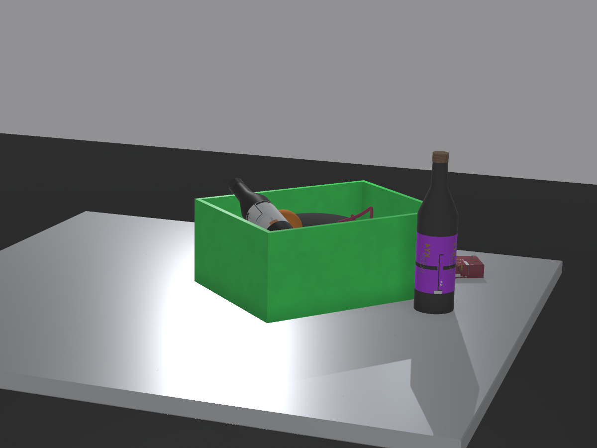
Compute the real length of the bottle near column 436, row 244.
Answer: ~0.31 meters
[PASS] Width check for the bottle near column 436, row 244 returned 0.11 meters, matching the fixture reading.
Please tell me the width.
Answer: 0.11 meters
